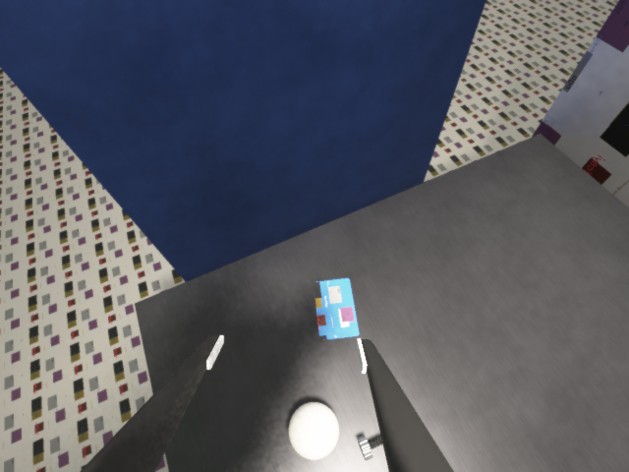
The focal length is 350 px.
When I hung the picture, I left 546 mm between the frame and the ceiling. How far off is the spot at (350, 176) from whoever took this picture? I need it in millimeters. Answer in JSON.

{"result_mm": 935}

